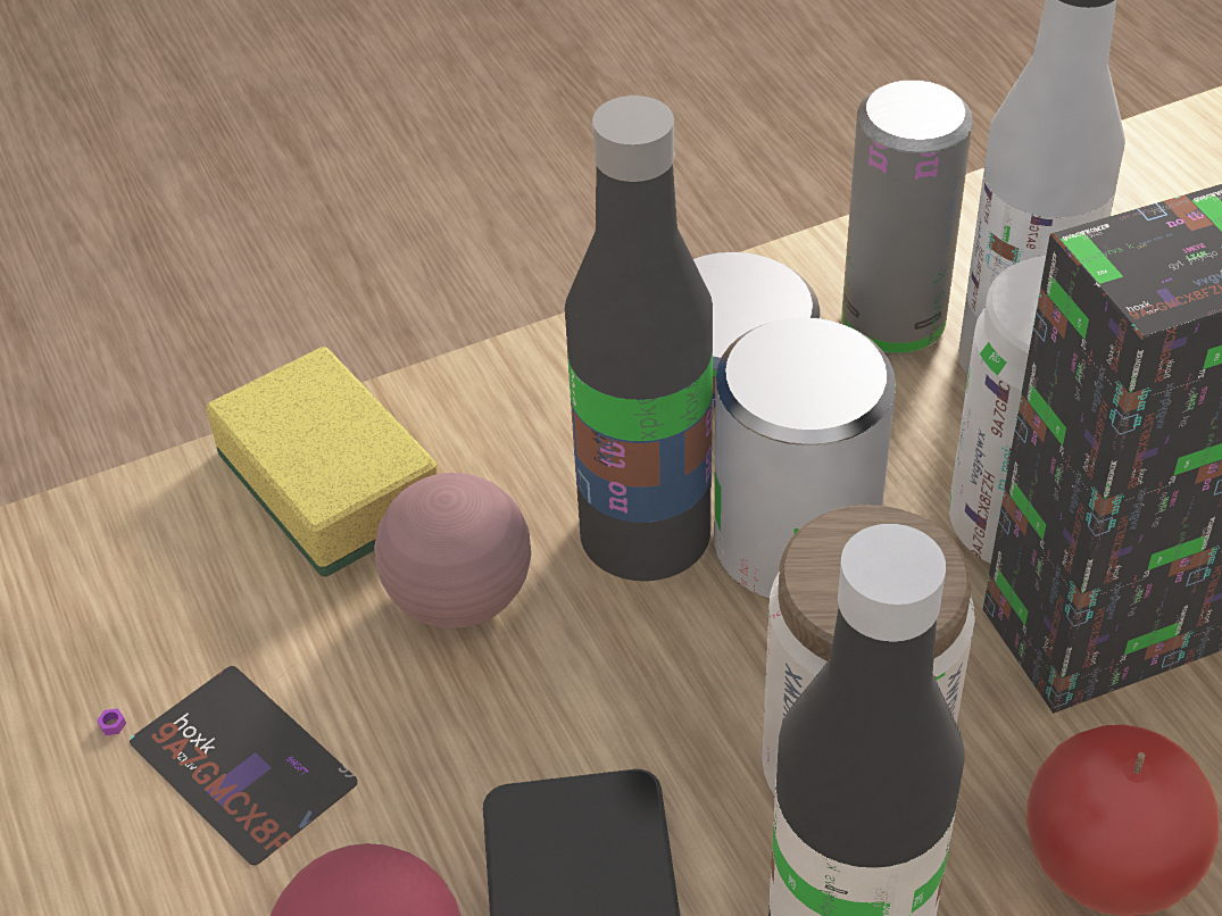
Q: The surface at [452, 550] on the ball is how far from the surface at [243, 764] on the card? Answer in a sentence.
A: The surface at [243, 764] on the card and the surface at [452, 550] on the ball are 122 mm apart.
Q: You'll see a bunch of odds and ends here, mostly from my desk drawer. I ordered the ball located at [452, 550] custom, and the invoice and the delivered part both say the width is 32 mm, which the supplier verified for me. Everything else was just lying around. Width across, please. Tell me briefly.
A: In reality, the ball located at [452, 550] is 32 mm wide.
